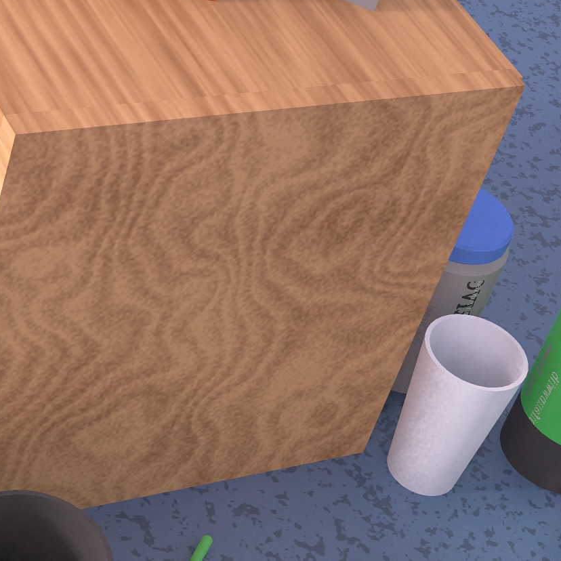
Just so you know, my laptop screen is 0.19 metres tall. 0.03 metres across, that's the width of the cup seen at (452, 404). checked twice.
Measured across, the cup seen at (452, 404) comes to 0.03 metres.
